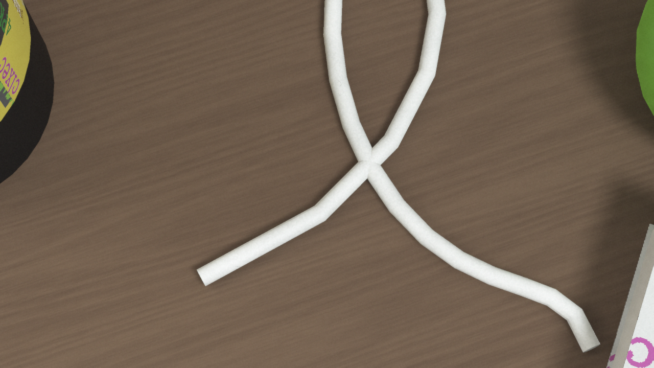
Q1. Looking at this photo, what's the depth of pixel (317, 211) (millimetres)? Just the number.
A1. 451

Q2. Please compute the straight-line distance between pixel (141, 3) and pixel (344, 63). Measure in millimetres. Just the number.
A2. 79

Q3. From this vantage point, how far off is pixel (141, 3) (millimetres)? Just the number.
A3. 480

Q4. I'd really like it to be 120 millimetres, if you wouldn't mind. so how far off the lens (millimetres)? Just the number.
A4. 480

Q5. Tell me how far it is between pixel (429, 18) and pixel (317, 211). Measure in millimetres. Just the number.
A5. 84

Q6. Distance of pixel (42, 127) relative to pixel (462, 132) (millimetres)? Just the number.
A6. 150

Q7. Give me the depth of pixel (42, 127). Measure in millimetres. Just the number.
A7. 463

